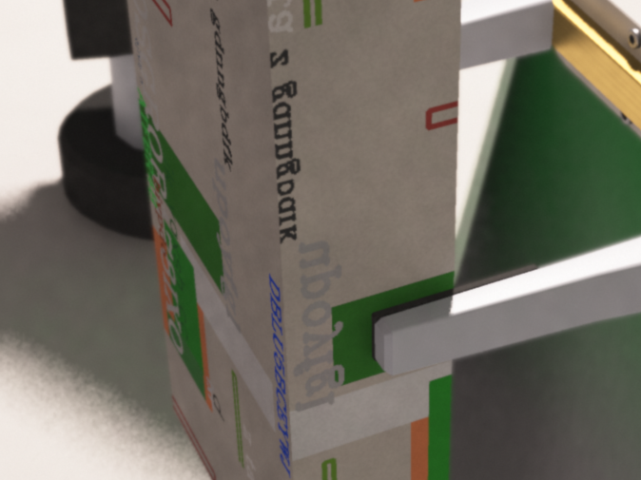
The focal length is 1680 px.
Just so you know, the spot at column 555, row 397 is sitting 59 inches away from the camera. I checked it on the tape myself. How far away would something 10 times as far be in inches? 590 inches.
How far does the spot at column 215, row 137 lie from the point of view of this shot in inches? About 11 inches.
